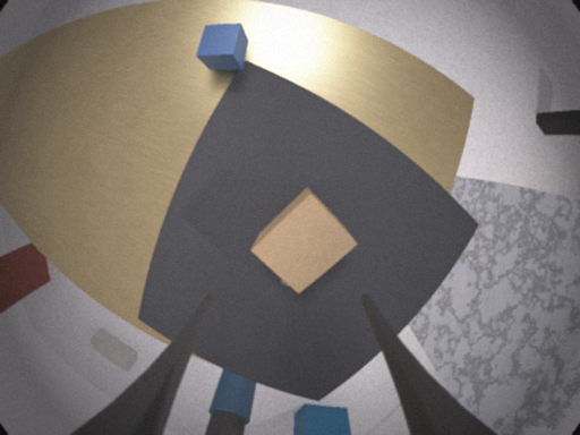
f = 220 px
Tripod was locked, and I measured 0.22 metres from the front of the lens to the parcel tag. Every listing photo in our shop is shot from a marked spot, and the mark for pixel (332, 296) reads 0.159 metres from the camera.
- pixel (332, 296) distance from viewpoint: 0.159 metres
